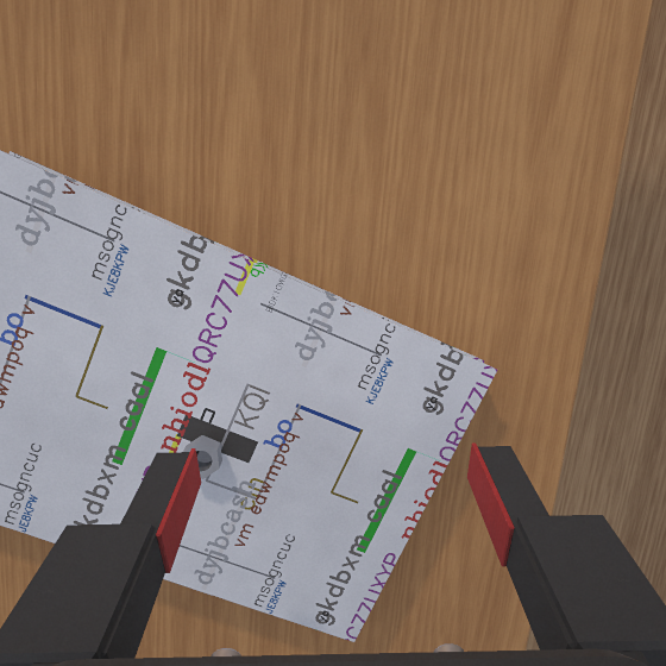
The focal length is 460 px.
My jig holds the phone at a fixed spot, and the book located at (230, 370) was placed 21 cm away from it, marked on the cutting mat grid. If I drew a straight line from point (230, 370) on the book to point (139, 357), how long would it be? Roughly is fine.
4 cm
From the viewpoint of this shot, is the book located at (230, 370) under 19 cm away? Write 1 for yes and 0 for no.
0
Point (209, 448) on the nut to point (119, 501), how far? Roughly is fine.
6 cm
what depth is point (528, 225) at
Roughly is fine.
22 cm
